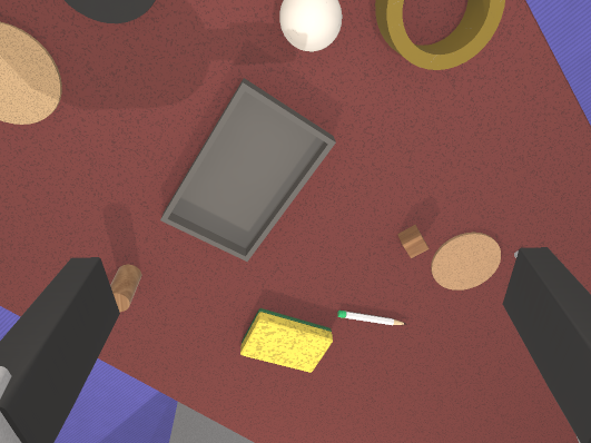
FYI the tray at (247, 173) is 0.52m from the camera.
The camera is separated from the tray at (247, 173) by 0.52m.
